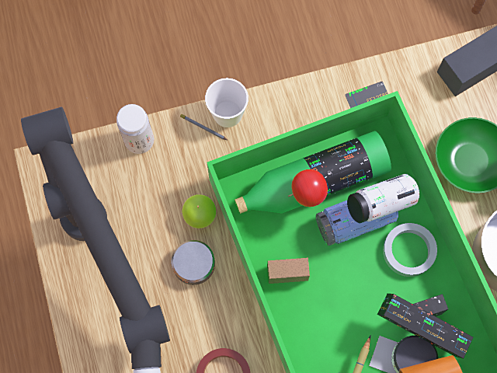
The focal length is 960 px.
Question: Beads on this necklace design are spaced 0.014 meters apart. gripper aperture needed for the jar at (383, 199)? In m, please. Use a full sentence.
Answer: Width-wise, the jar at (383, 199) comes in at 0.06 meters.

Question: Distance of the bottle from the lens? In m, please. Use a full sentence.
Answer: The scene depth at the bottle is 1.87 meters.

